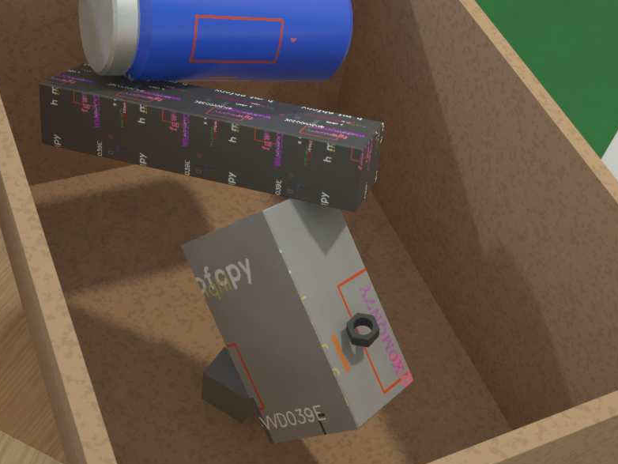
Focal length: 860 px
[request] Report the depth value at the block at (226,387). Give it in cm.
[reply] 55.2 cm.
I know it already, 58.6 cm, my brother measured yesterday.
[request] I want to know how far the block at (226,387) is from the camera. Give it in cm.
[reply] 58.6 cm.
